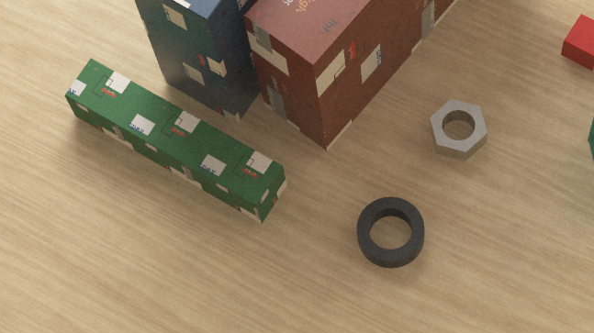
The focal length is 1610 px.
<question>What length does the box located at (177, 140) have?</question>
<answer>0.18 metres.</answer>
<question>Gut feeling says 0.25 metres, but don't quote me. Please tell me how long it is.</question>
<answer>0.18 metres.</answer>
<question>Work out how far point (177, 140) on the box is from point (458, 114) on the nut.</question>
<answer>0.21 metres.</answer>
